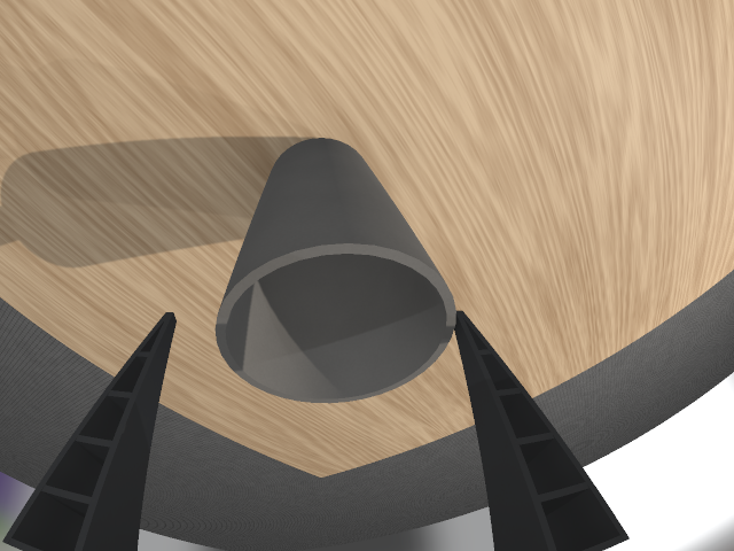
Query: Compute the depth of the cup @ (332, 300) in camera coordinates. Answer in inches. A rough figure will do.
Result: Somewhere near 6 inches.
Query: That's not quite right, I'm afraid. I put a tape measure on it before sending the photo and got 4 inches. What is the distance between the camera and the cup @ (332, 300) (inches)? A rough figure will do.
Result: That's given as 4 inches.
